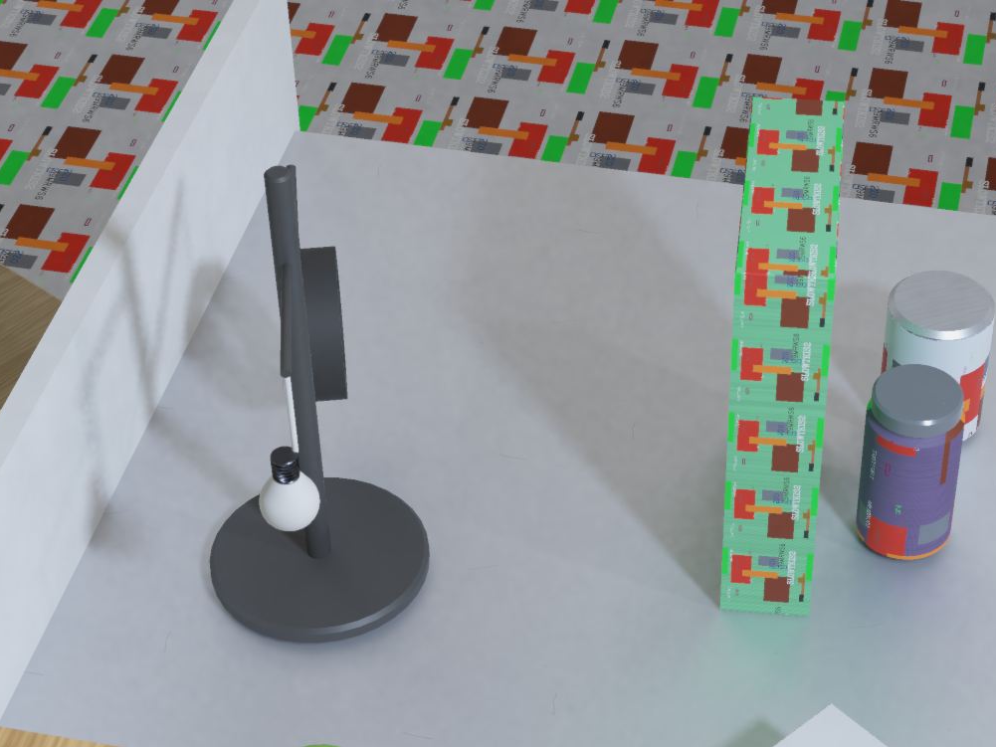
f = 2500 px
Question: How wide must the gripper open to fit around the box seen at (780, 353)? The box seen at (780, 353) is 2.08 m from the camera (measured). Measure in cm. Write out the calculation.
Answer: Distance from the camera = 208.0 cm (from the question)
Endpoints: (732, 353), (829, 359)
Size in the image = sqrt((829 - 732)^2 + (359 - 353)^2) = 97 px
Real size = distance from the camera * size in the image / focal length = 208.0 * 97 / 2500 = 8.1 cm
